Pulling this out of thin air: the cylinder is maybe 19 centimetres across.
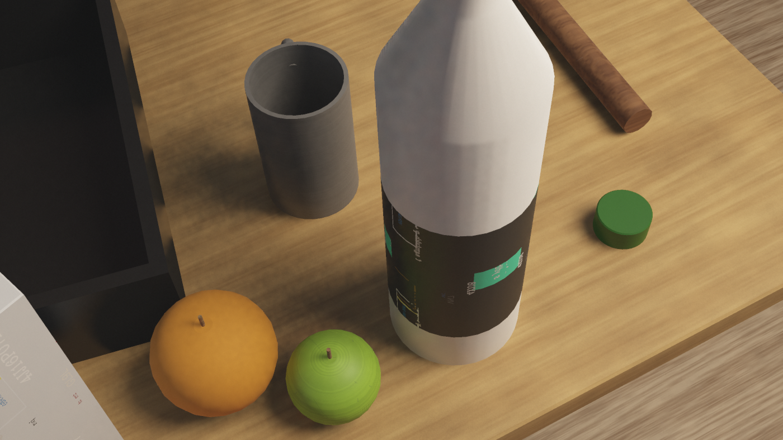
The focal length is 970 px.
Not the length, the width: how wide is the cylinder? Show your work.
Distance from the camera ≈ 67.8 cm
Opposite edges: (595, 212), (649, 226)
Span in the image = sqrt((649 - 595)^2 + (226 - 212)^2) = 56 px
True span = distance from the camera * span in the image / focal length = 67.8 * 56 / 970 = 3.9 cm
